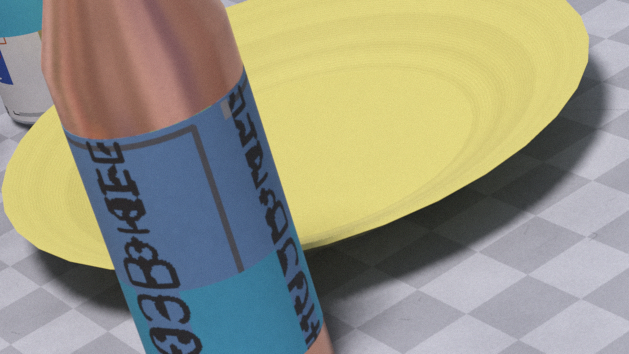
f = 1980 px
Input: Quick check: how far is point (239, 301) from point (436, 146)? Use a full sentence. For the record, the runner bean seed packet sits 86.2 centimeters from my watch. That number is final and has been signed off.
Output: Measured in 3D, the distance from point (239, 301) to point (436, 146) is 14.5 centimeters.
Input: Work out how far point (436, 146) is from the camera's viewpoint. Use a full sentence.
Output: Point (436, 146) has a depth from the camera of 64.3 centimeters.
